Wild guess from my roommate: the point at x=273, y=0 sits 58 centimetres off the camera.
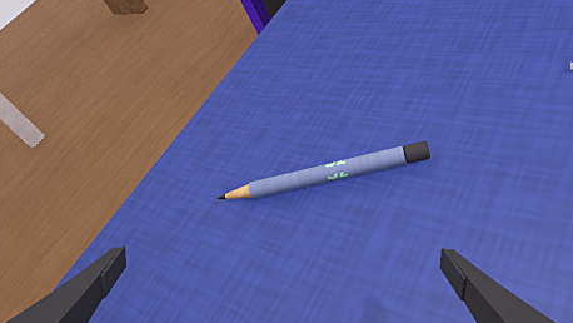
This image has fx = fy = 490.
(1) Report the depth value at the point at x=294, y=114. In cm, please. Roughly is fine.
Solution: Roughly 32 centimetres.
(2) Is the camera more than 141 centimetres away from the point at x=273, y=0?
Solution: Yes.
